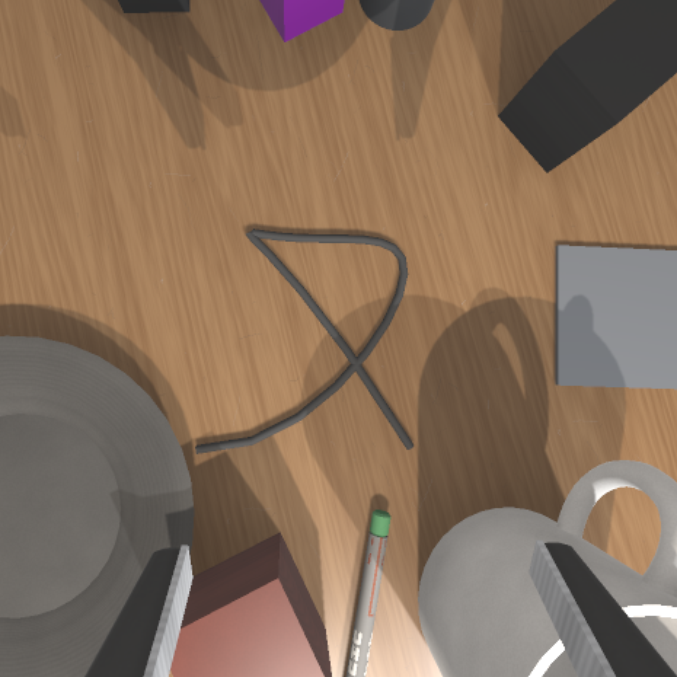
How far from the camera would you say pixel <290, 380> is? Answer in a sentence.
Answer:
Pixel <290, 380> sits about 9 in away.
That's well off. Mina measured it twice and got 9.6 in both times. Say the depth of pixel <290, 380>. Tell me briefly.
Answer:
9.6 in from the camera.
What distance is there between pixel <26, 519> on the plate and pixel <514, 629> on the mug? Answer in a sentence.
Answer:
I get 8.2 in.
